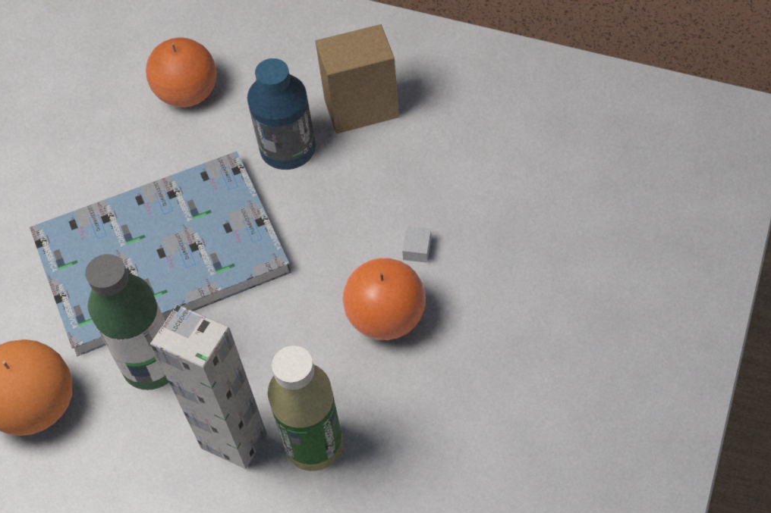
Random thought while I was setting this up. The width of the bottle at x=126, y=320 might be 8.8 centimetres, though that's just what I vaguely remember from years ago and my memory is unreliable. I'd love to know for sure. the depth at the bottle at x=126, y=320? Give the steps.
Real size ≈ 5.0 cm
Endpoints: (100, 336), (158, 307)
Size in pixels = √((158 - 100)² + (336 - 307)²) = 65 px
Focal length ≈ 1230 px
Distance = focal length · real size / size in pixels = 1230 · 5.0 / 65 = 94.6 cm
